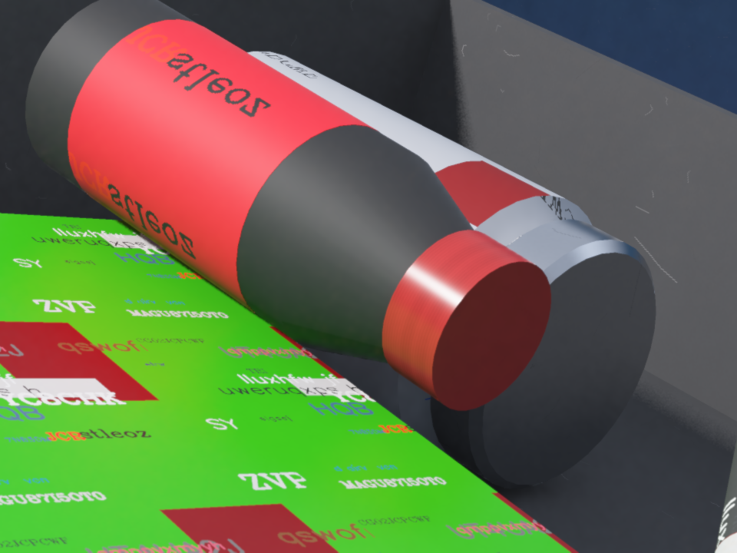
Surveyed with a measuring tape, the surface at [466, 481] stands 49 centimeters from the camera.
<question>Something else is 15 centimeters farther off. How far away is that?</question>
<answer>That comes to 64 centimeters.</answer>
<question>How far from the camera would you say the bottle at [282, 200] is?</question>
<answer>The range from the camera to the bottle at [282, 200] is 53 centimeters.</answer>
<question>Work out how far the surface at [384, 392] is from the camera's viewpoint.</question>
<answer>The distance from the camera to the surface at [384, 392] is 61 centimeters.</answer>
